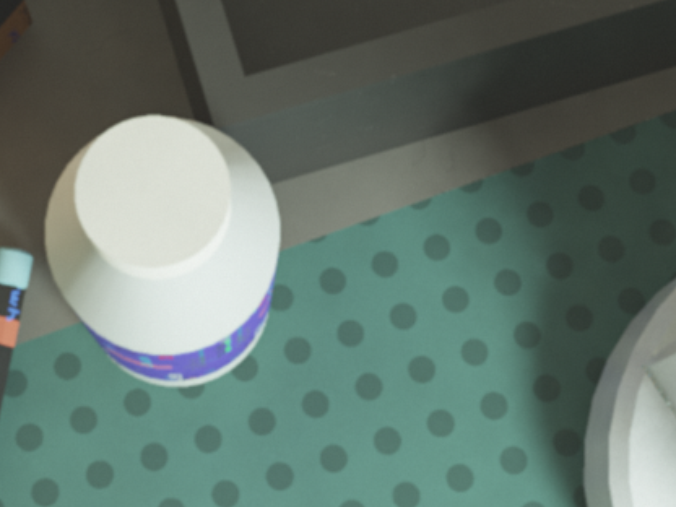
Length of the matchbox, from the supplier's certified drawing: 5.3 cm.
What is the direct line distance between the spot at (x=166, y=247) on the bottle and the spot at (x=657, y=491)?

15.4 cm.

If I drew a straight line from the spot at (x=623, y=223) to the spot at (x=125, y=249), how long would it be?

18.3 cm.

